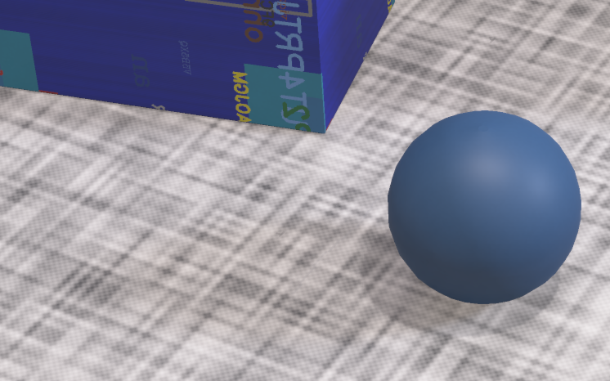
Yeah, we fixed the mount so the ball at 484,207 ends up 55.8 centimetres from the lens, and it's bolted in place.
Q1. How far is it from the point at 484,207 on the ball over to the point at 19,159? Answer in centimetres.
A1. 17.1 centimetres

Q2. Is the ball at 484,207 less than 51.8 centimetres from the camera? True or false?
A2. false

